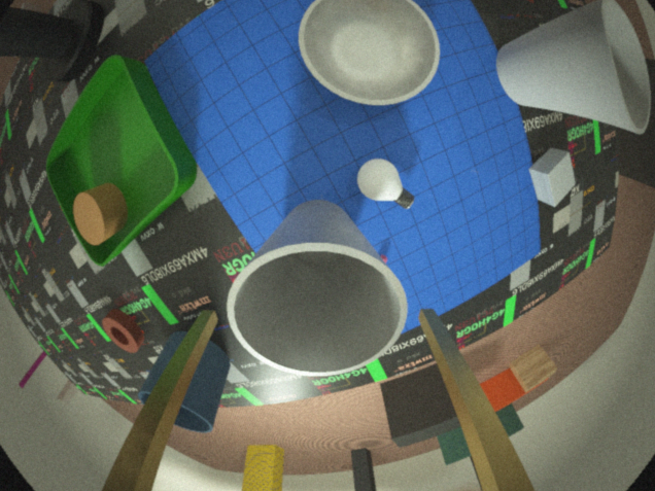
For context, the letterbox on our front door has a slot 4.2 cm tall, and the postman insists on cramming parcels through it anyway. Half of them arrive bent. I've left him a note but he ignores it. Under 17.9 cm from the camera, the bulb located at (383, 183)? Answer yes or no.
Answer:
yes
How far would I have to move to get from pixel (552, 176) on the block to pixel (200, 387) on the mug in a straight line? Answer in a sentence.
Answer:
Pixel (552, 176) on the block and pixel (200, 387) on the mug are 37.3 cm apart.
